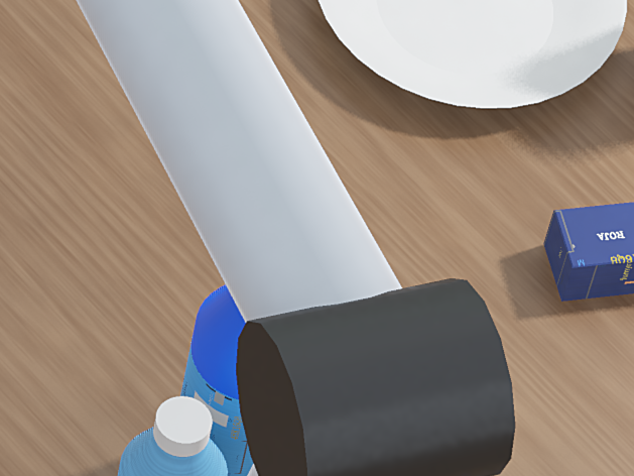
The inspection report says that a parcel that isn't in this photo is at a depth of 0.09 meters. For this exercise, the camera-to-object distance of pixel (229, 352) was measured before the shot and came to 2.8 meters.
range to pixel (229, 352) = 2.8 meters.
